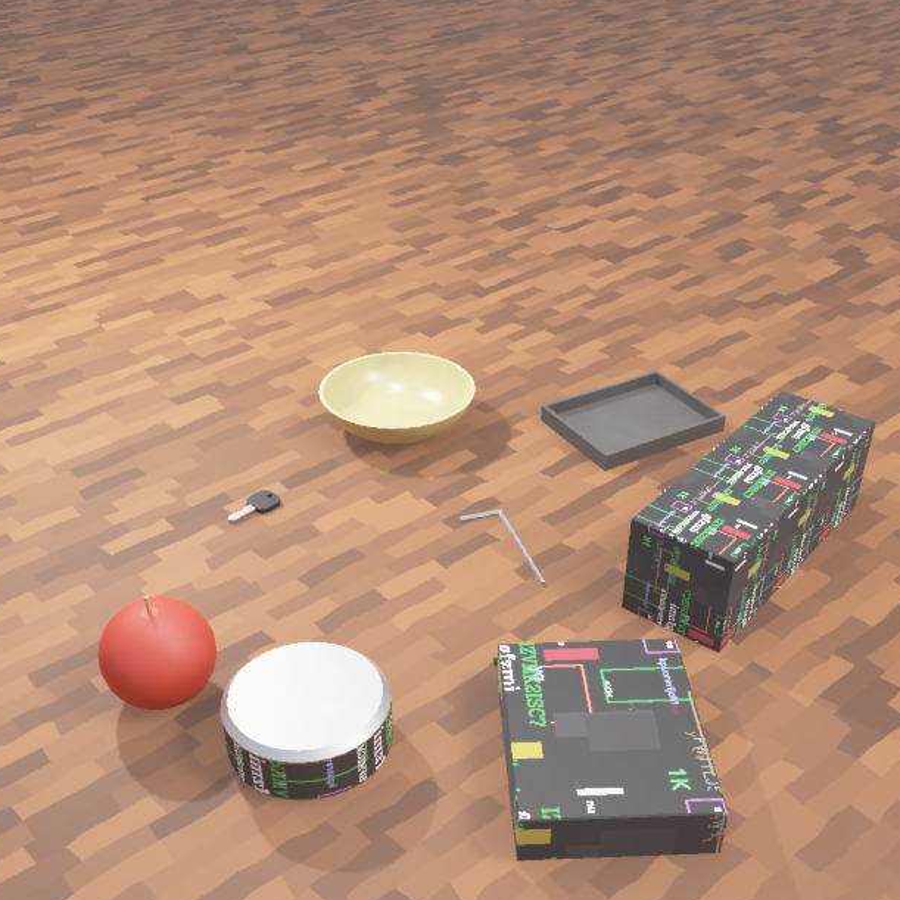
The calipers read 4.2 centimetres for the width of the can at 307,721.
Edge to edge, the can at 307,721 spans 4.2 centimetres.
